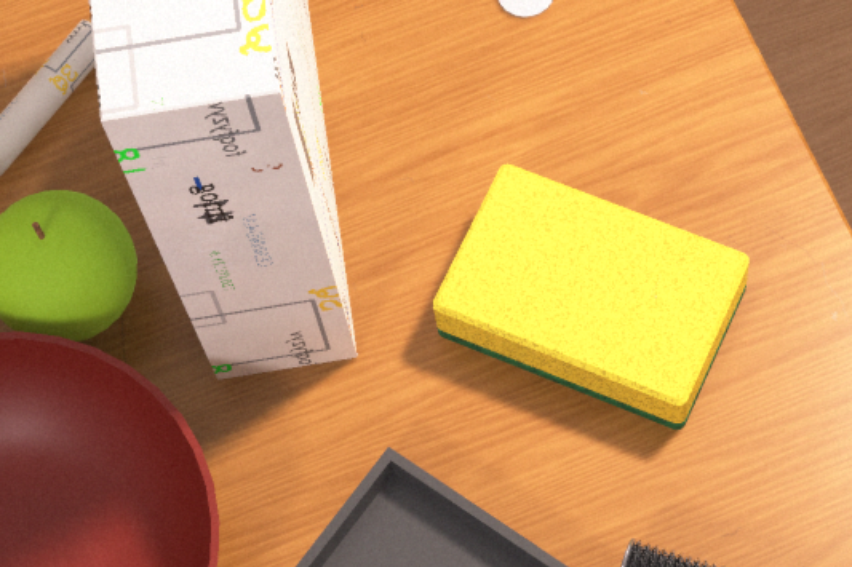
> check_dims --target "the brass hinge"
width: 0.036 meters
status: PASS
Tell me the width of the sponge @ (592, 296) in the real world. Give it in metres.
Maybe 0.072 m.
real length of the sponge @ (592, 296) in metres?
Approximately 0.107 m.
